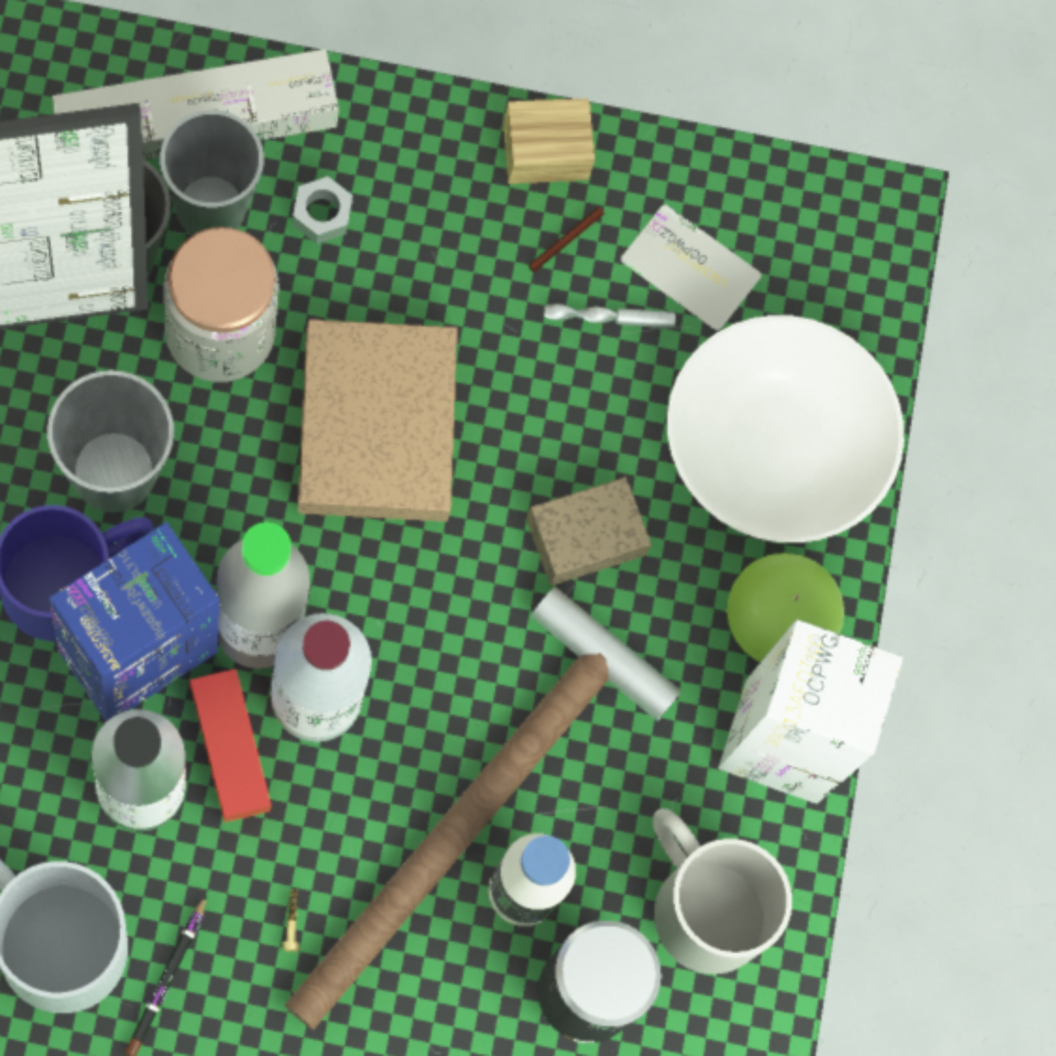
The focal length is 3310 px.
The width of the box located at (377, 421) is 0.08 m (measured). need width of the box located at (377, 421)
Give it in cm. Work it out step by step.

Real size ~ 8.0 cm, as given
Answer: 8.0 cm
